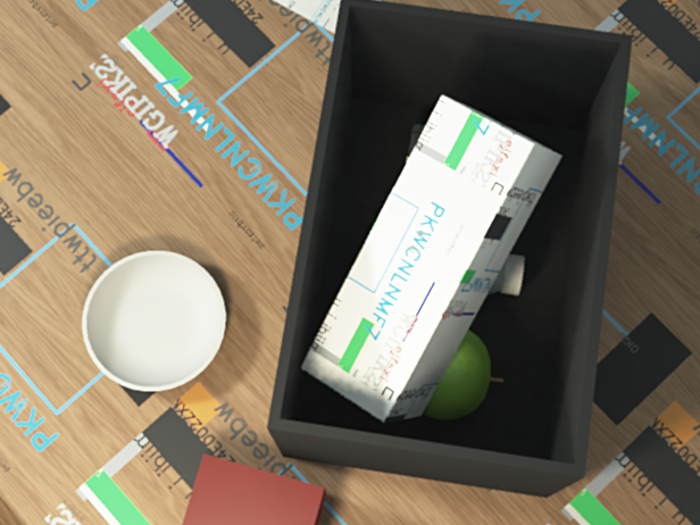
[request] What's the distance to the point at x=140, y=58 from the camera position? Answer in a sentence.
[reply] Along the camera's viewing axis, the point at x=140, y=58 is 105.4 centimetres out.
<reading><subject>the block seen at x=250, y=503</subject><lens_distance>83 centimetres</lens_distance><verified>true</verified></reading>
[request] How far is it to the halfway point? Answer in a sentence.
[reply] Going by the figure you gave, it's 41.5 centimetres.
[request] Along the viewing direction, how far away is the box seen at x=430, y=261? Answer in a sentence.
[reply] In camera coordinates, the box seen at x=430, y=261 has a depth of 77.4 centimetres.
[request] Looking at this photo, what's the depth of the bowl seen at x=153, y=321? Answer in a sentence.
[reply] The range from the camera to the bowl seen at x=153, y=321 is 91.3 centimetres.
